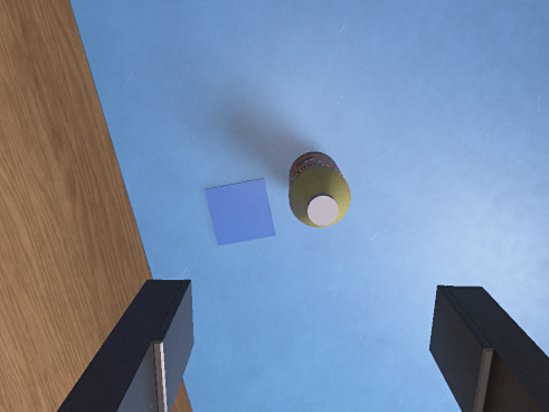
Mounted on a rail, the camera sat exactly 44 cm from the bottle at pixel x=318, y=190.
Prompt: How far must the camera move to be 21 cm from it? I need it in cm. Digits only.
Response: 23

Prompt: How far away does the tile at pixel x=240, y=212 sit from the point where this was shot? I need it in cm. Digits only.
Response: 60

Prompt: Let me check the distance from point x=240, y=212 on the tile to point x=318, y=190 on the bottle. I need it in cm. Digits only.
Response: 18

